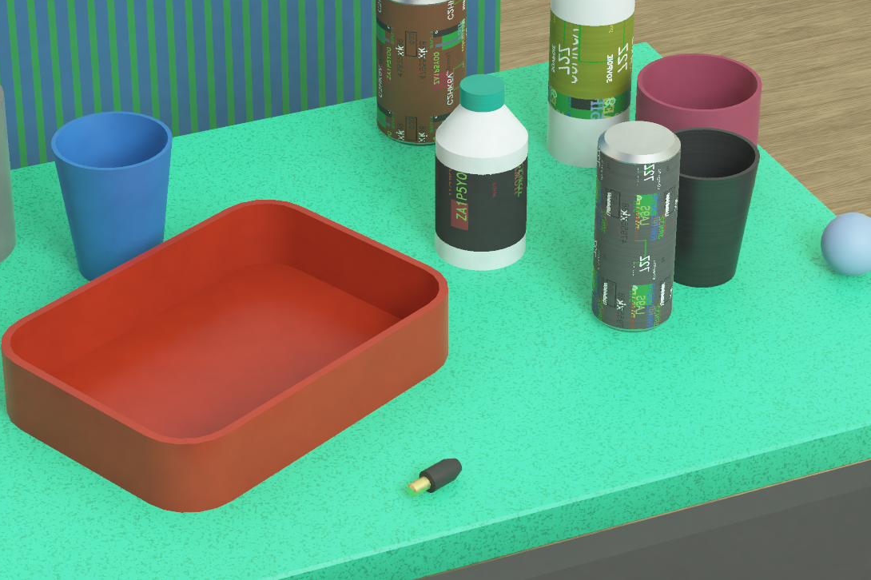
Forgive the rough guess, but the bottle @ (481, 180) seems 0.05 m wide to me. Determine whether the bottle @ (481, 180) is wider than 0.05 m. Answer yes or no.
Yes.

